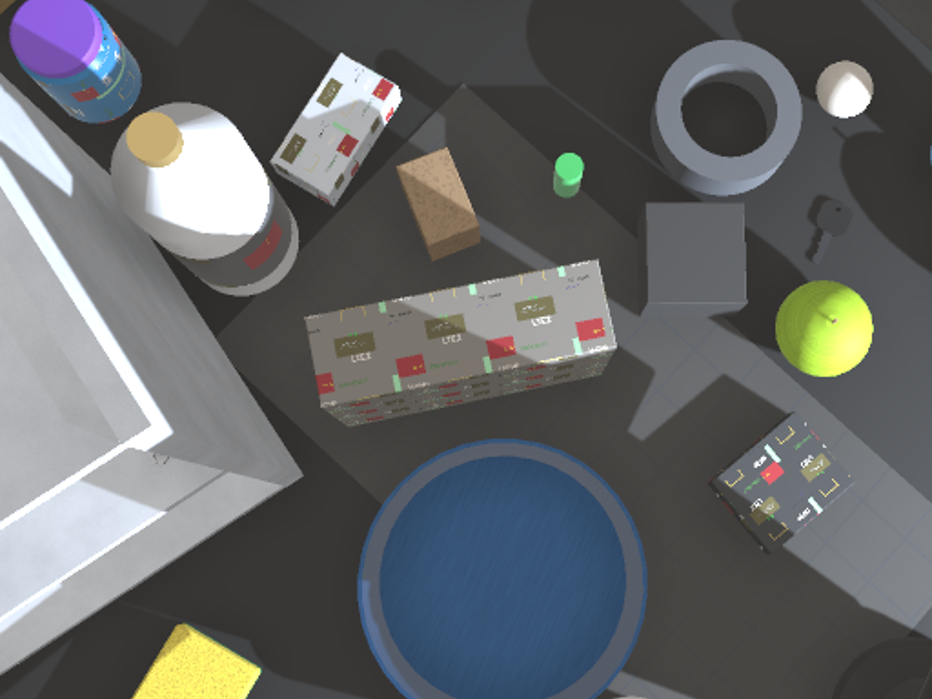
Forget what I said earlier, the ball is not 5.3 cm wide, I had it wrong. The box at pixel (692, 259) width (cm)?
8
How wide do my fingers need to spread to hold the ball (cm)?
4.1
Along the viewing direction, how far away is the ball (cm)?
119.1
